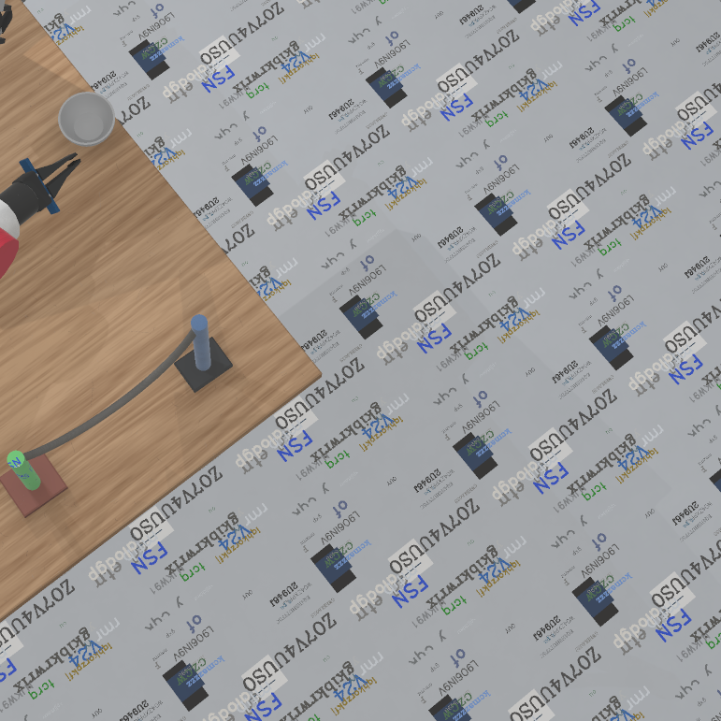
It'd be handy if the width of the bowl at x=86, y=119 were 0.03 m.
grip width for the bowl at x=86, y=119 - 0.08 m.
